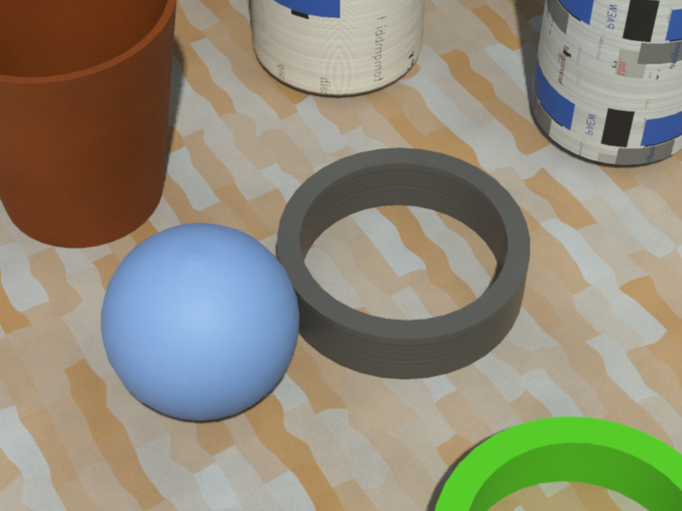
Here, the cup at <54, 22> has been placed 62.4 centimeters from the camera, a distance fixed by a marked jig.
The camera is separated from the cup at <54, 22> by 62.4 centimeters.
